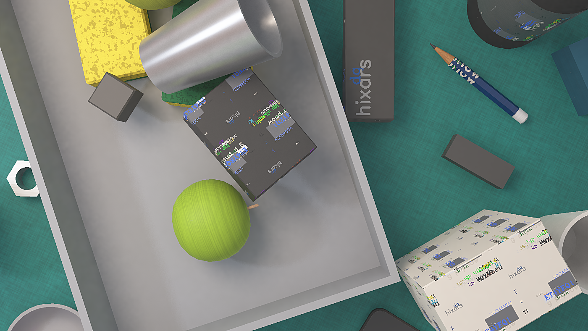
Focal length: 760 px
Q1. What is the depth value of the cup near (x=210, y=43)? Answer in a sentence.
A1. The cup near (x=210, y=43) has a depth from the camera of 0.588 m.

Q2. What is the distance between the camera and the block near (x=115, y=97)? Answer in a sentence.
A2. The distance from the camera to the block near (x=115, y=97) is 0.642 m.

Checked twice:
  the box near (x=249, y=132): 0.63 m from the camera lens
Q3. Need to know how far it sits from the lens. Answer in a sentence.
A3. The distance between the lens and the box near (x=249, y=132) is 0.63 m.

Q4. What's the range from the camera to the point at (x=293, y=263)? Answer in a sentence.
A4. The z-distance from the camera to the point at (x=293, y=263) is 0.703 m.

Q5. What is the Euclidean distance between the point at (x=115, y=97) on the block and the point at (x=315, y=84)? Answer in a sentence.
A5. In the real scene, the point at (x=115, y=97) on the block and the point at (x=315, y=84) are separated by 0.182 m, point to point.

